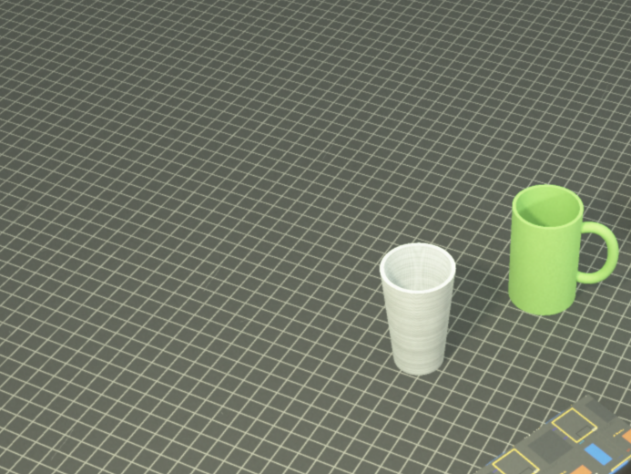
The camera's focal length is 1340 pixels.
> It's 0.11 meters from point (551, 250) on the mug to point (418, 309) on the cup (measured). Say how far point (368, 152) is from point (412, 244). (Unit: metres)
0.228
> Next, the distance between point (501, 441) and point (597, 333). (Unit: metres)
0.121
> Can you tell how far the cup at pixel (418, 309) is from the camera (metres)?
0.849
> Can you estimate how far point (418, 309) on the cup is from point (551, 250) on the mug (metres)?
0.11
